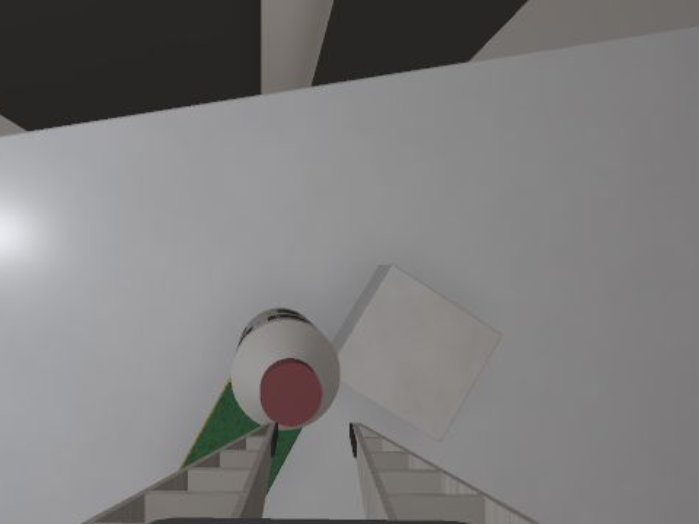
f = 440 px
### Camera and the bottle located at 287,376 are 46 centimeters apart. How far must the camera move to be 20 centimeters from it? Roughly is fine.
26 centimeters

